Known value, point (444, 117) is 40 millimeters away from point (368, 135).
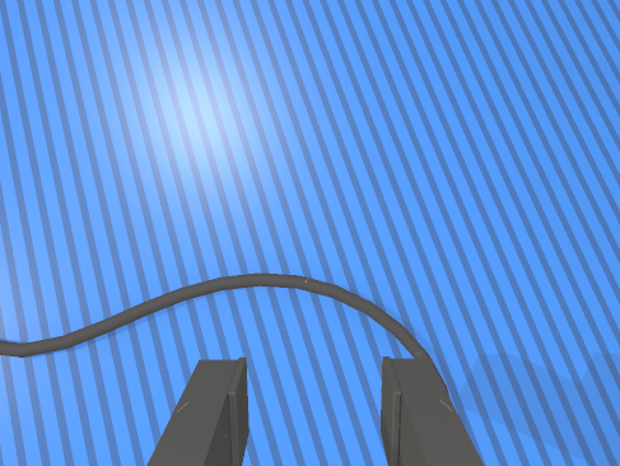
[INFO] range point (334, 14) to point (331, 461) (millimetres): 215
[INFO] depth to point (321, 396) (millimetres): 194
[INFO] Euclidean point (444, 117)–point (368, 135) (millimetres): 40
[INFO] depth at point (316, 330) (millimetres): 200
